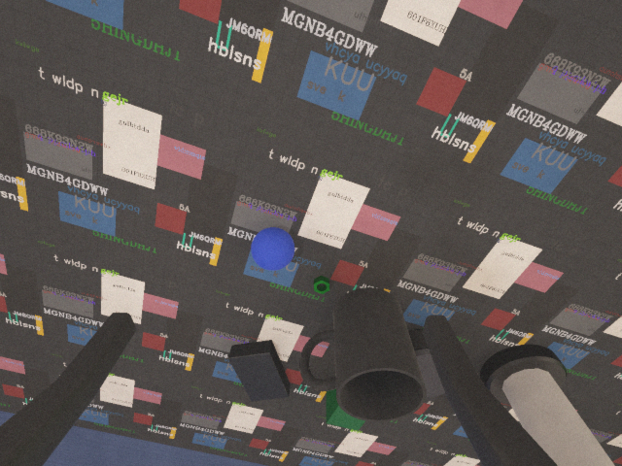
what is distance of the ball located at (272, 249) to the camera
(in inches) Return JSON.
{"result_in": 10.5}
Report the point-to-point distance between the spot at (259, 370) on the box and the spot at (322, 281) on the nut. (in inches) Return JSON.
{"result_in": 5.8}
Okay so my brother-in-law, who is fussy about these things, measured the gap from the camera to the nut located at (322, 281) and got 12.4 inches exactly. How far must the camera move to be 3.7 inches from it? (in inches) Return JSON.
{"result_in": 8.7}
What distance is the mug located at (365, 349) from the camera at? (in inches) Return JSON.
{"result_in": 10.3}
